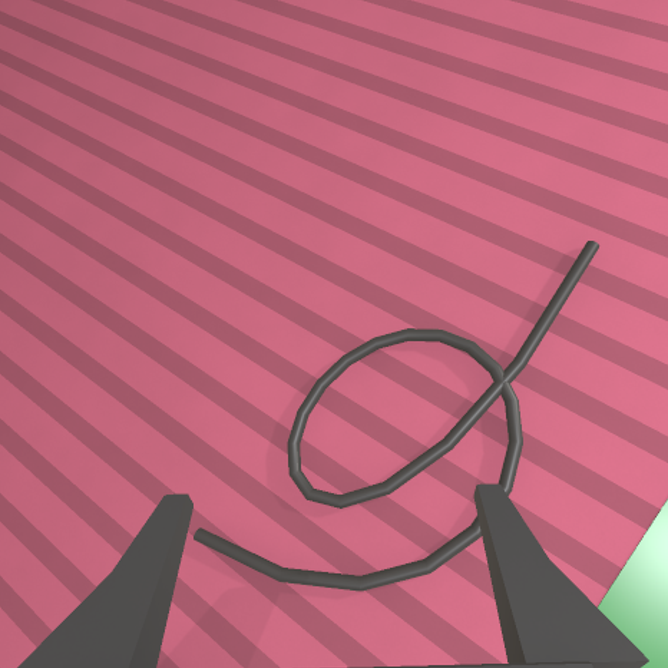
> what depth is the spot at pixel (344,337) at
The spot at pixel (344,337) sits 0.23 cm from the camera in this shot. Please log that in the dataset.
0.23 cm can't be right. It looks like about 18.9 cm.
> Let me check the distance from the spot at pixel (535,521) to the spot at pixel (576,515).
1.4 cm
